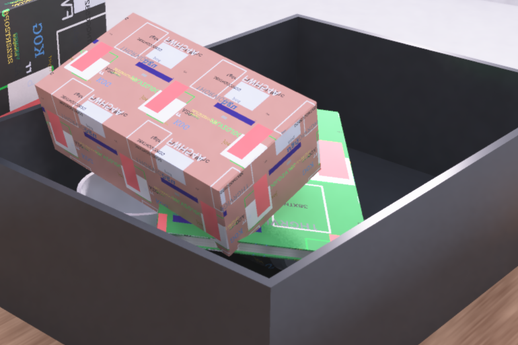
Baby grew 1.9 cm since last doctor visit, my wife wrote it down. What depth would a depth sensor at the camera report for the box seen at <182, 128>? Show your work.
Physical size ≈ 18.5 cm
Endpoints: (73, 56), (295, 193)
Size in pixels = √((295 - 73)² + (193 - 56)²) = 261 px
Focal length ≈ 1060 px
Depth = focal length · physical size / size in pixels = 1060 · 18.5 / 261 = 75.1 cm
